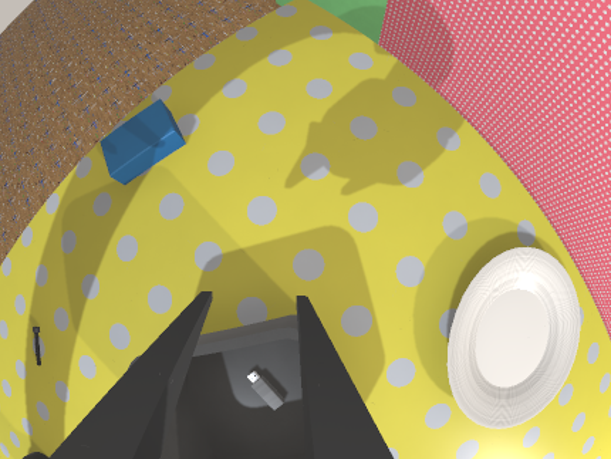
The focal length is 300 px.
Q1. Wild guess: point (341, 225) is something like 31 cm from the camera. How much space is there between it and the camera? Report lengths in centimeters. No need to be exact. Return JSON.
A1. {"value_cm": 23}

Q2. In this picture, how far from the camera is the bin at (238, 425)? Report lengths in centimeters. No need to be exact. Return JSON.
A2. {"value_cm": 20}

